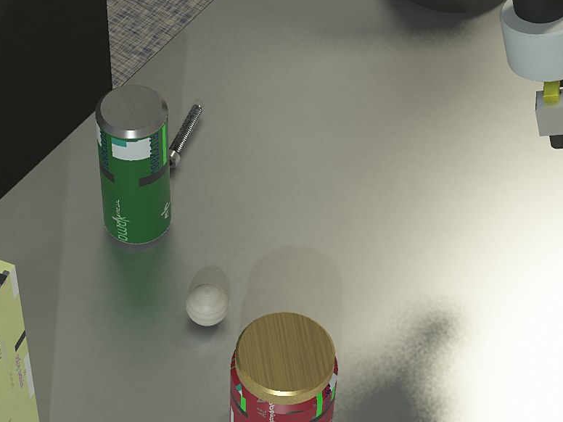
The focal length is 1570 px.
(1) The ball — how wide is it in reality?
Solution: about 3.1 cm
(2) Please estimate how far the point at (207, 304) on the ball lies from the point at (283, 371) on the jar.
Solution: about 13.3 cm
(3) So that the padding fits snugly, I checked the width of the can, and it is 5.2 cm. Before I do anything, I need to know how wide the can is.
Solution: 5.2 cm
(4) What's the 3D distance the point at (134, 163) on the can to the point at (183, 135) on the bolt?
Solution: about 14.5 cm
